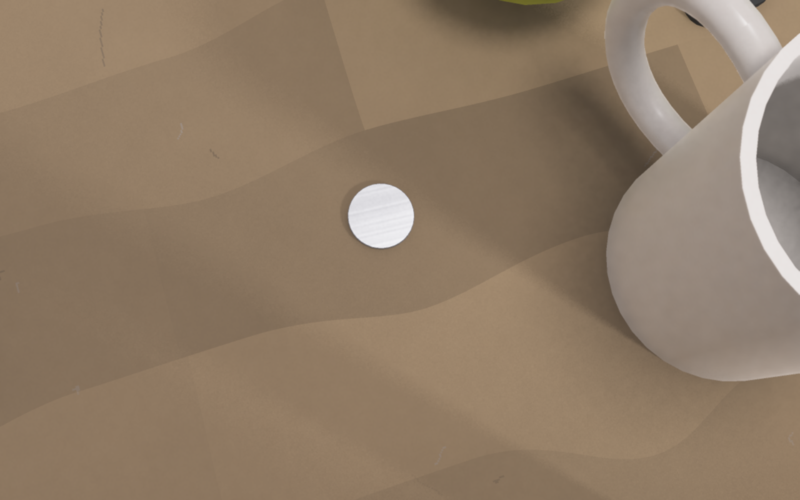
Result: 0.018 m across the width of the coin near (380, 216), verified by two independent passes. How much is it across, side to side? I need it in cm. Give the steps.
True span ≈ 1.8 cm (from the question)
No estimate is needed, so the answer is 1.8 cm.
